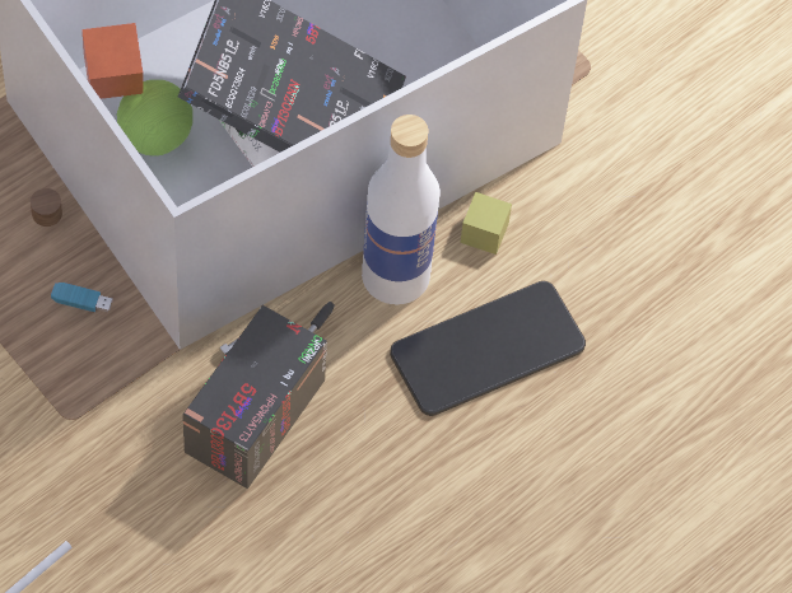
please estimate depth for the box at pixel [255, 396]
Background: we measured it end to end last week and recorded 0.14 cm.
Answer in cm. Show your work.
0.14 cm can't be right, so I'll go by the picture.
Real size ~ 14.0 cm
Opposite edges: (206, 463), (303, 327)
Size in pixels = sqrt((303 - 206)**2 + (463 - 327)**2) = 167 px
Focal length ~ 2870 px
Distance = focal length * real size / size in pixels = 2870 * 14.0 / 167 = 240.6 cm
